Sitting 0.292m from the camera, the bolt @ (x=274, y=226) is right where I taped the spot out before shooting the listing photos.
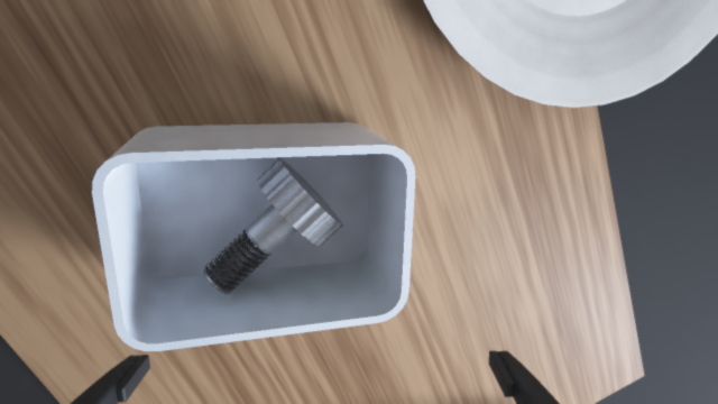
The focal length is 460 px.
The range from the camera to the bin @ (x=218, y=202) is 0.32m.
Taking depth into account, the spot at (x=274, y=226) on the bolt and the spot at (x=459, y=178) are 0.155m apart.
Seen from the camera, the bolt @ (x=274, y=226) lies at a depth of 0.292m.
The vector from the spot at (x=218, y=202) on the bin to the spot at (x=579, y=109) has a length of 0.29m.
